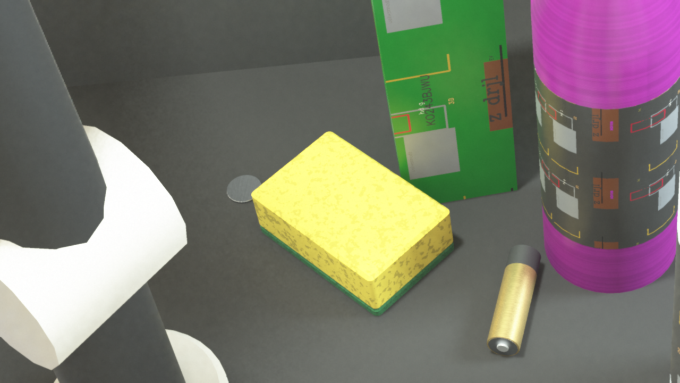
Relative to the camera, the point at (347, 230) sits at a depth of 0.856m.
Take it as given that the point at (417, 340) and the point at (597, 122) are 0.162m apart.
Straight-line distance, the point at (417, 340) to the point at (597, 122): 0.162m.
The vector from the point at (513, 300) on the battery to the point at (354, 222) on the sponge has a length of 0.094m.
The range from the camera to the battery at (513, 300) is 0.764m.
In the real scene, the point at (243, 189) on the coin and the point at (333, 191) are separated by 0.074m, point to point.
